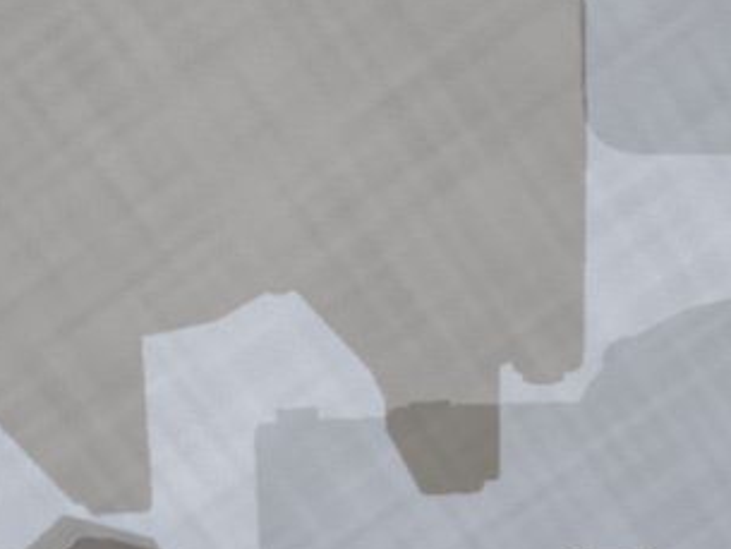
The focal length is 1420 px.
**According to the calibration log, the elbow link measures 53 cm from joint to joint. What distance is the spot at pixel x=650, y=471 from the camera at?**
17.5 cm

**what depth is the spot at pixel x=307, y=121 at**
16.3 cm

